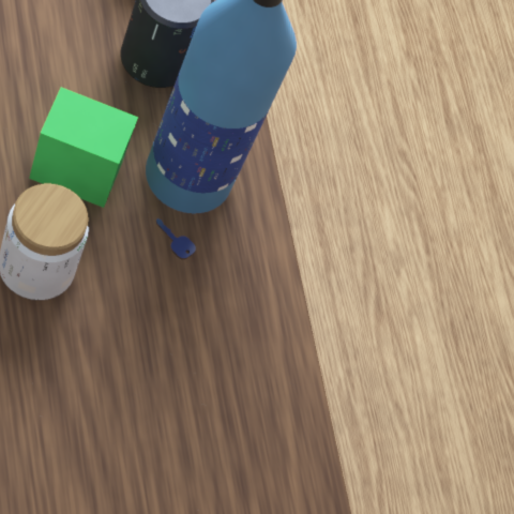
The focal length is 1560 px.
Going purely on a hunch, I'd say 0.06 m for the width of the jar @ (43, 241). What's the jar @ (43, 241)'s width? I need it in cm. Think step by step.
Depth ≈ 138.2 cm
Endpoints: (4, 232), (82, 251)
Size in pixels = √((82 - 4)² + (251 - 232)²) = 80 px
Actual size = depth × size in pixels / focal length = 138.2 × 80 / 1560 = 7.1 cm
